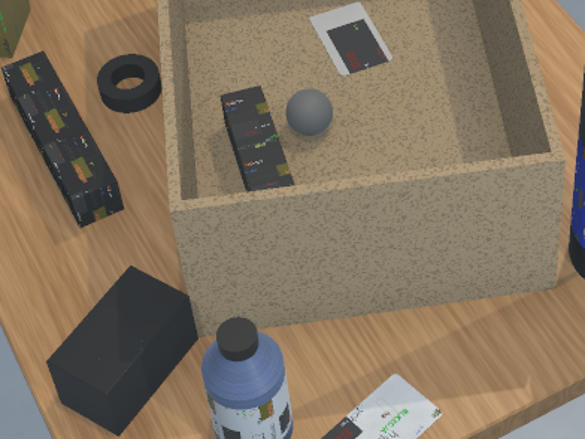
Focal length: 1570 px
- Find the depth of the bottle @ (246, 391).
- The bottle @ (246, 391) sits 114 cm from the camera.
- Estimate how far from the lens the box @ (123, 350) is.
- In camera coordinates, the box @ (123, 350) has a depth of 121 cm.
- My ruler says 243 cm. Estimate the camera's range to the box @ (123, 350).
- The camera is separated from the box @ (123, 350) by 243 cm.
